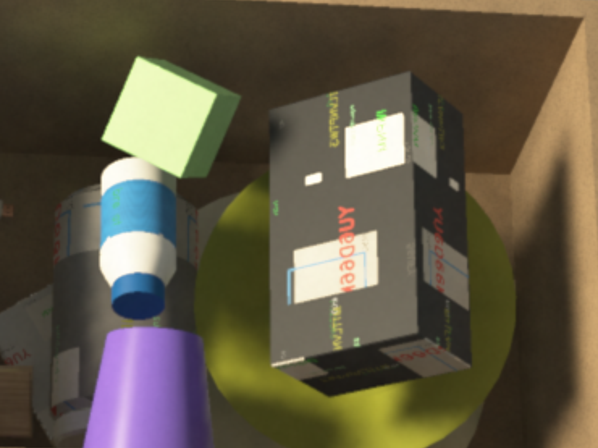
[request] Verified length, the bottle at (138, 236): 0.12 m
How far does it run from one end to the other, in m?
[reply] 0.12 m
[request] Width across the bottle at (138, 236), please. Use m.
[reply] 0.05 m
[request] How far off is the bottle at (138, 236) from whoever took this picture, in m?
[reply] 1.8 m
